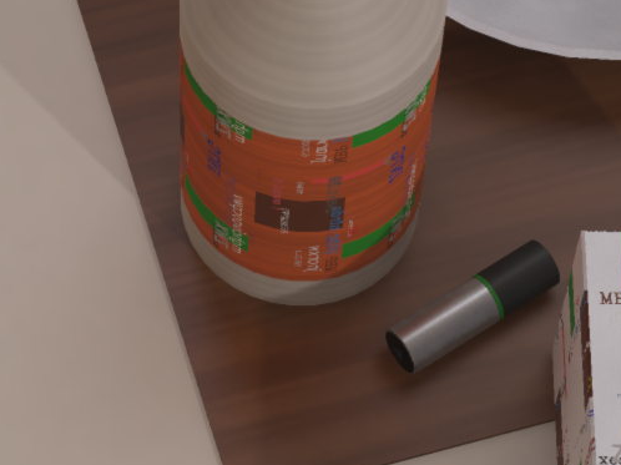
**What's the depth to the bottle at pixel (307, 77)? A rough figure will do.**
0.74 m

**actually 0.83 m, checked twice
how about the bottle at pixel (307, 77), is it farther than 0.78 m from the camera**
yep

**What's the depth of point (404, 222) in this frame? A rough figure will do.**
0.93 m

